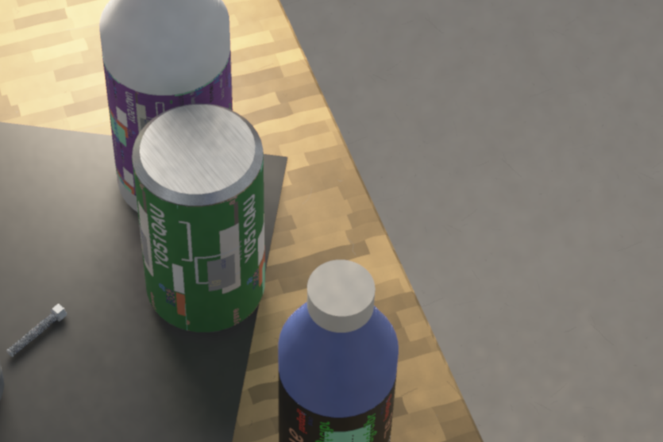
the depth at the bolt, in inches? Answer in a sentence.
The camera is 35.1 inches from the bolt.
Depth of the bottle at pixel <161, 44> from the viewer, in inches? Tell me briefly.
33.4 inches.
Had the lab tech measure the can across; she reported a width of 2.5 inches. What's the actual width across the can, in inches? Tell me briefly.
Using the given value, 2.5 inches.
